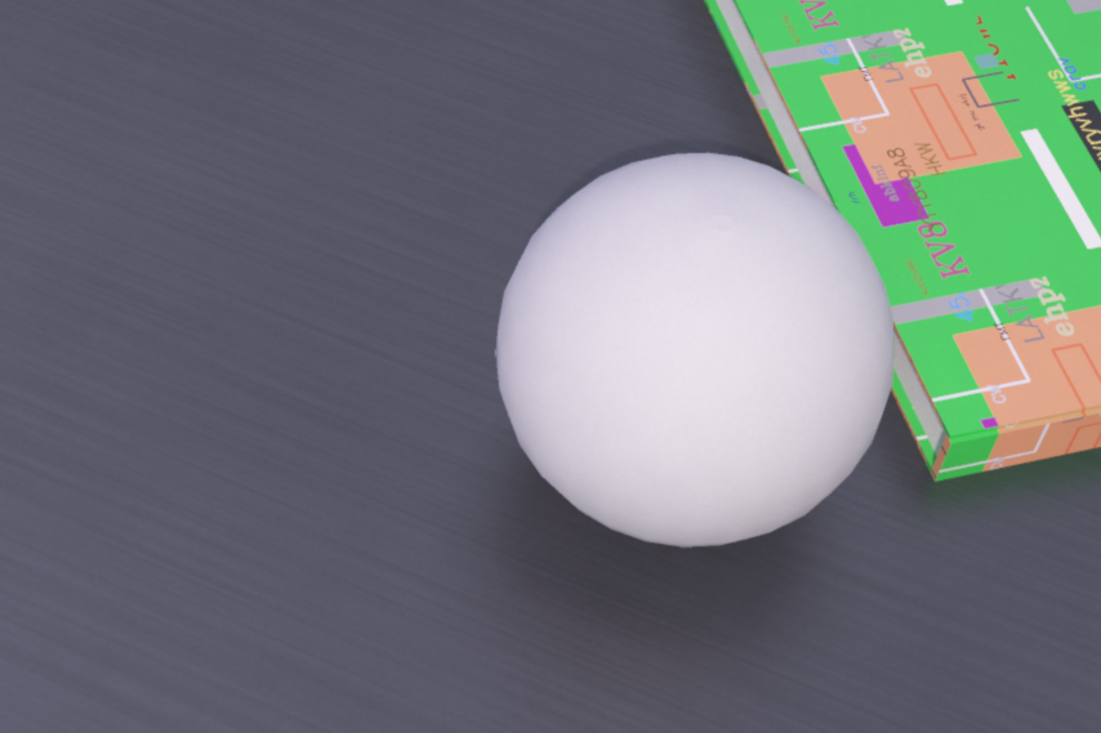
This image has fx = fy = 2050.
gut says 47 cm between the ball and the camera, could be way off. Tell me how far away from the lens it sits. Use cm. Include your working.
Actual span ≈ 6.4 cm
Opposite edges: (496, 350), (892, 350)
Span in the image = 892 - 496 = 396 px
Distance = focal length × actual span / span in the image = 2050 × 6.4 / 396 = 33.1 cm
